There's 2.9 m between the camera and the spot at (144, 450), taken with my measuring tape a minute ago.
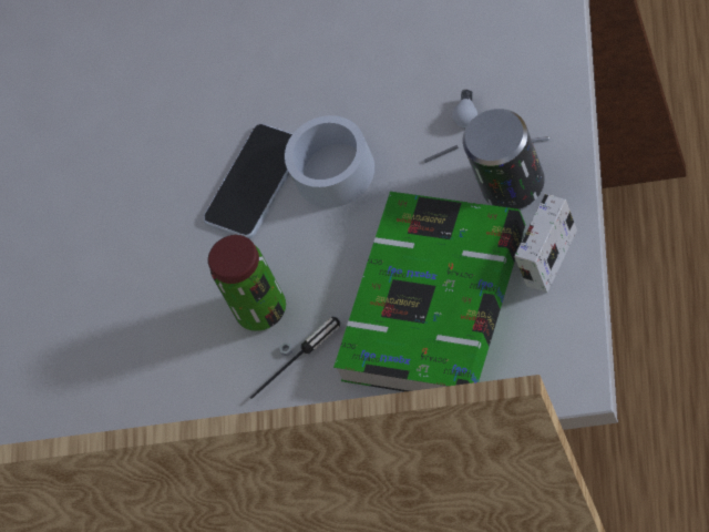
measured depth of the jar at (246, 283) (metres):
3.4
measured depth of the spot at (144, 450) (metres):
2.9
